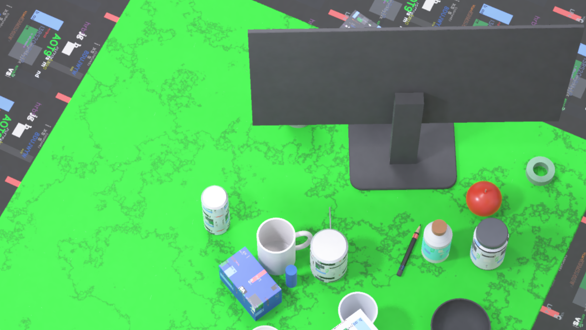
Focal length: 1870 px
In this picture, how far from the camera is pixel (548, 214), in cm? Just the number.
381
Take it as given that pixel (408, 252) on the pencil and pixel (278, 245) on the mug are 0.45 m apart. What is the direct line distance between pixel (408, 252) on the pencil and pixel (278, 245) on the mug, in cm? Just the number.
45
